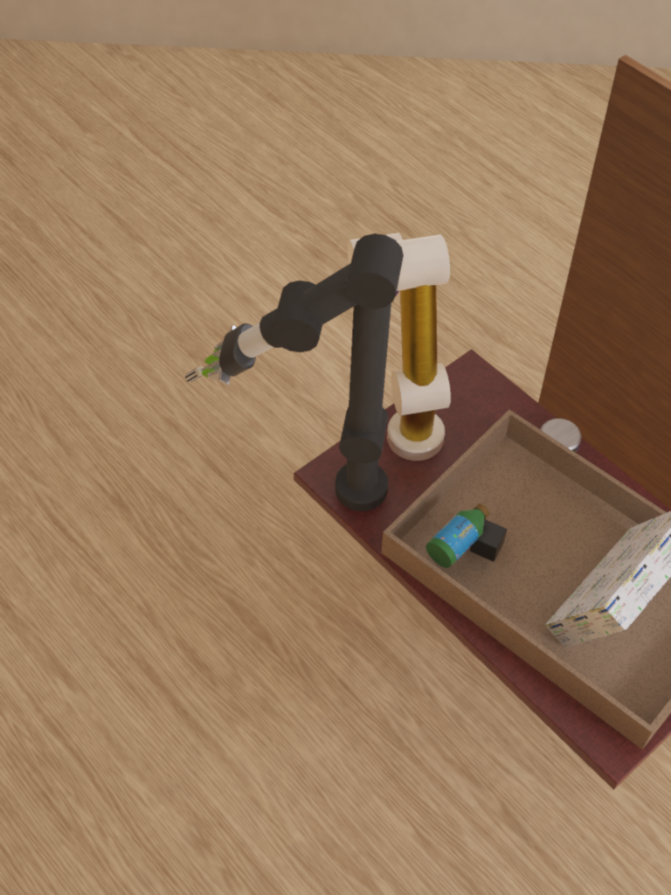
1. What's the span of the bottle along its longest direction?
around 15 cm
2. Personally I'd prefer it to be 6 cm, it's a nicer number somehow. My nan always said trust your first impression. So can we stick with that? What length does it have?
15 cm.
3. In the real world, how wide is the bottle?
It's about 6 cm across.
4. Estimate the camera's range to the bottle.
It's about 218 cm away.
